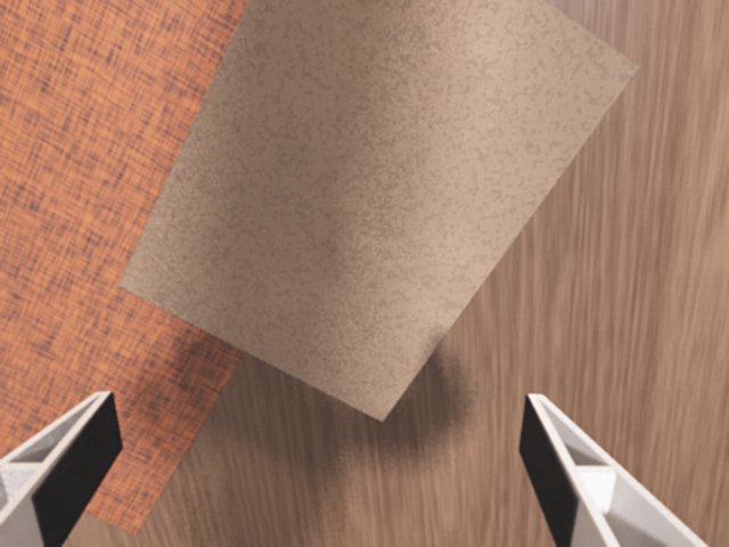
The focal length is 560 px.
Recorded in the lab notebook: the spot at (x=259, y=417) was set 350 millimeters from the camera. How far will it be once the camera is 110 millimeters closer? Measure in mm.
240 millimeters.
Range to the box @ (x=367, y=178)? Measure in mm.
About 228 millimeters.
